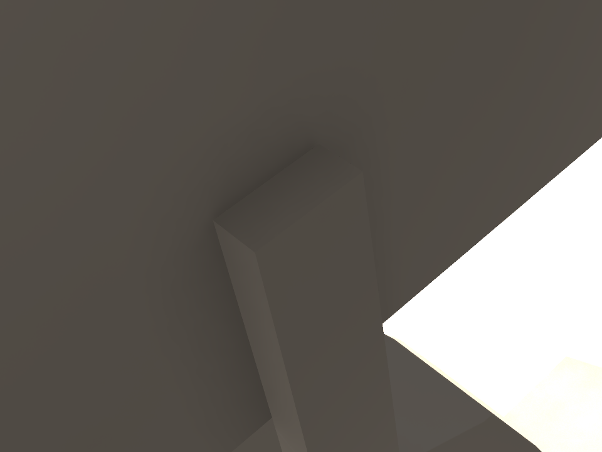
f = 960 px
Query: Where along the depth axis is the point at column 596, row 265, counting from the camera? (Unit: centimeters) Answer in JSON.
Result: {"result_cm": 67.8}
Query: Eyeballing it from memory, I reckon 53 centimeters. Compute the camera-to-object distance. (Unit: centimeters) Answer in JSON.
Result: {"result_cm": 67.8}
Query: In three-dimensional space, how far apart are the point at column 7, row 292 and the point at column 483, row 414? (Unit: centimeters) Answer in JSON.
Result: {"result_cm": 36.5}
